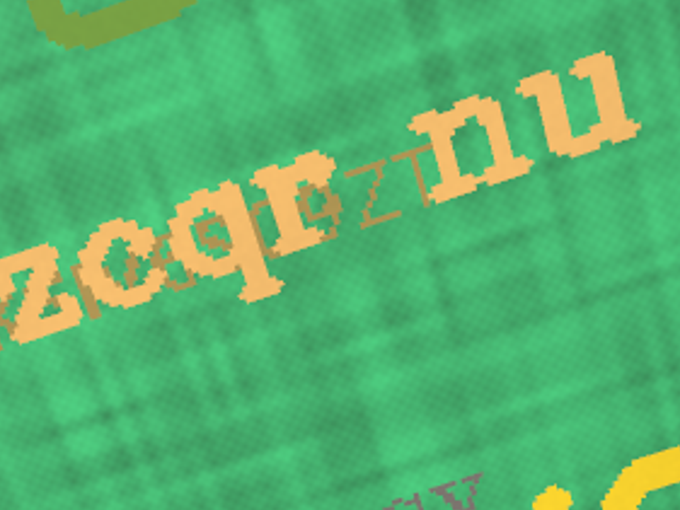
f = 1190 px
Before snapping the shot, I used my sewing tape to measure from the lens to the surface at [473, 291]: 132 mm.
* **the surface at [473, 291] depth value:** 132 mm
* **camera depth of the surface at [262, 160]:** 125 mm
